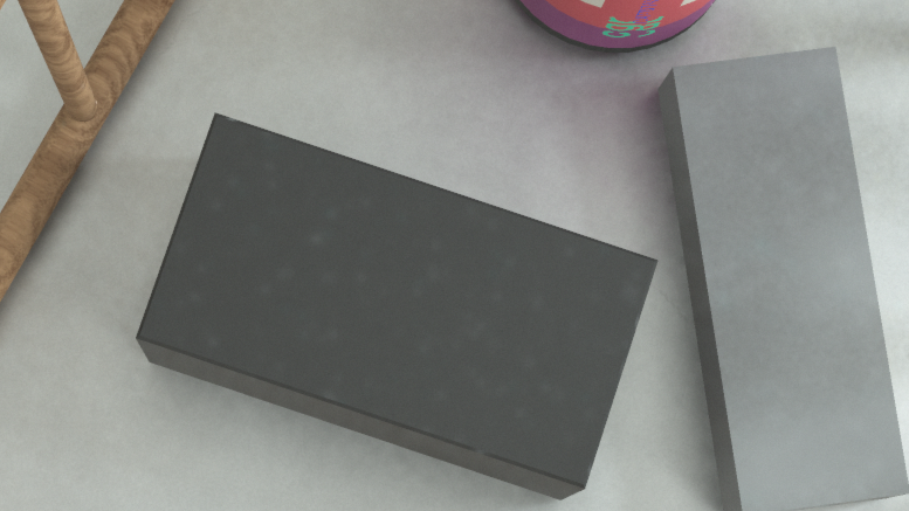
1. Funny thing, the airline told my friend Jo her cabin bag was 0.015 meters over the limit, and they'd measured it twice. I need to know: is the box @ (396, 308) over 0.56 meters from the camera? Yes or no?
no
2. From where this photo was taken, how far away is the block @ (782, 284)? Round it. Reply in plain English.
The block @ (782, 284) sits 0.51 meters from the camera.
